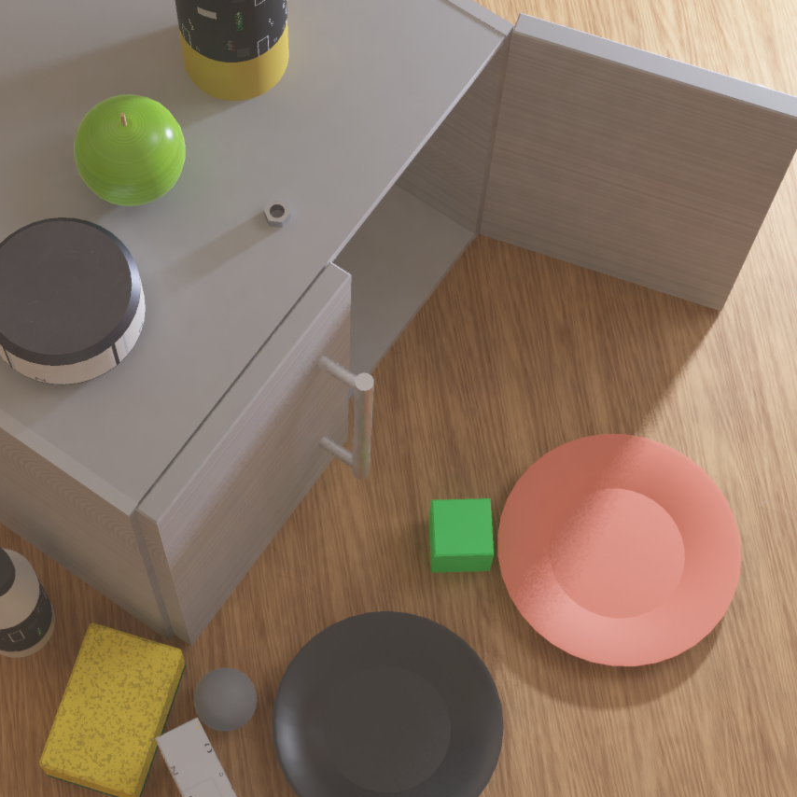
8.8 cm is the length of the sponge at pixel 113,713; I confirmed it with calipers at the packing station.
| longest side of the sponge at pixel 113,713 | 8.8 cm. |
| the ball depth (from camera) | 104.8 cm. |
